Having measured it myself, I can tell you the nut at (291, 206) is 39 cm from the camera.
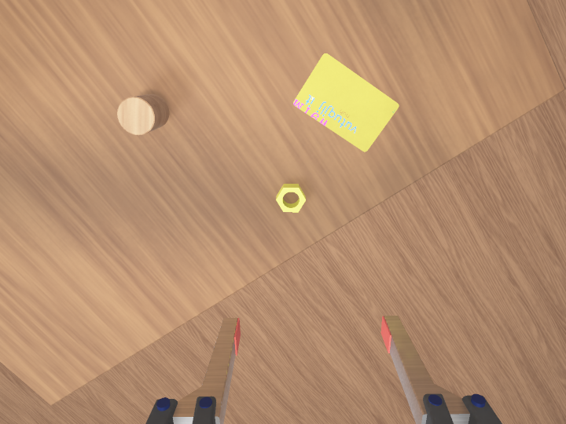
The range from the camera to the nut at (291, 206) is 39 cm.
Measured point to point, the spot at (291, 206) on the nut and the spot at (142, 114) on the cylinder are 16.1 cm apart.
